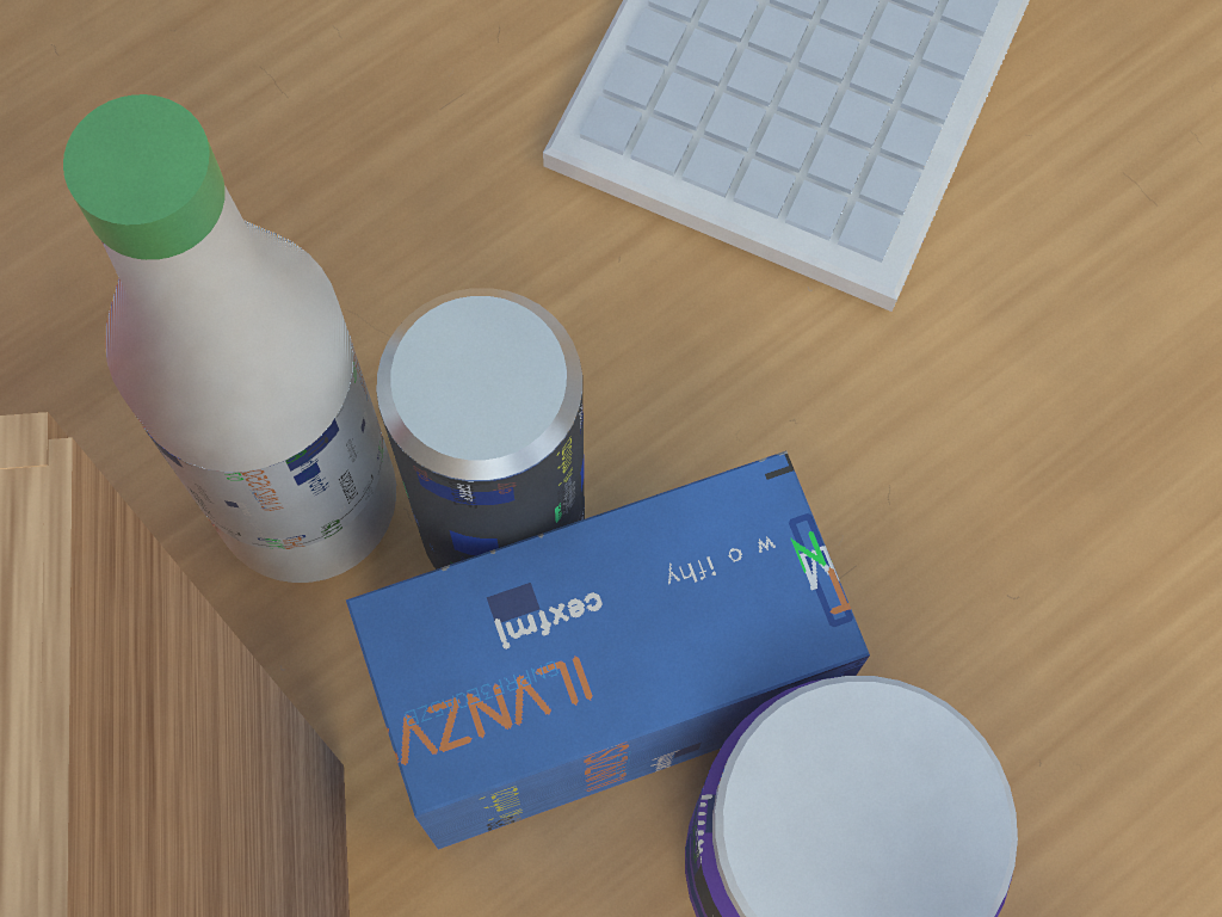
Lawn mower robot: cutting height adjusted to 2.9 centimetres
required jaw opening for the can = 5.1 centimetres
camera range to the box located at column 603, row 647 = 49.8 centimetres
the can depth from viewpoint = 46 centimetres
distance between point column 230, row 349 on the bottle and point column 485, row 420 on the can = 6.8 centimetres
